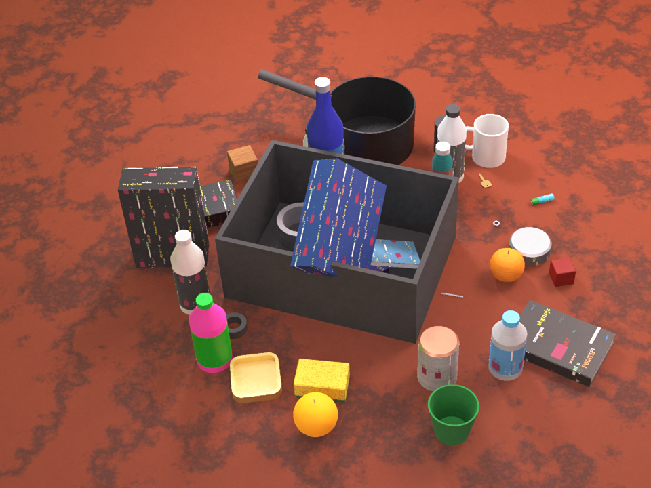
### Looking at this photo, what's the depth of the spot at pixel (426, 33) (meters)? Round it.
2.9

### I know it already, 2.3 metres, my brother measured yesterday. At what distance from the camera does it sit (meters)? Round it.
2.3

